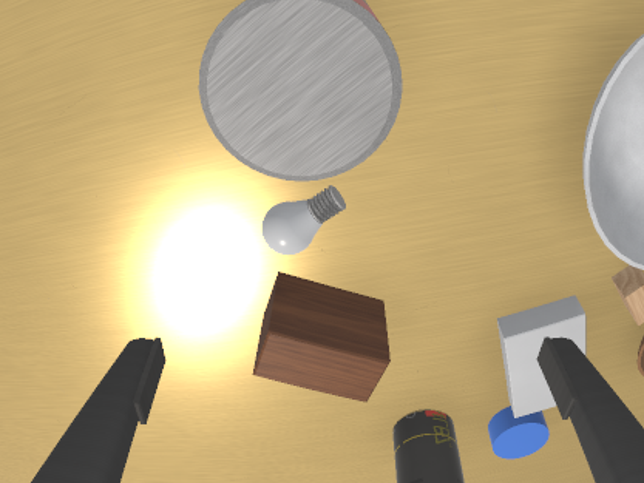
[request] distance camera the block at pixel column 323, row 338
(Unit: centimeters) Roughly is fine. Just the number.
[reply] 31
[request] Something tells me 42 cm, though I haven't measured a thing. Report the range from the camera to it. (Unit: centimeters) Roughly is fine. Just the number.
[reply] 31
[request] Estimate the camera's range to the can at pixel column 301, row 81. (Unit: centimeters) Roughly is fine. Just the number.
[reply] 18
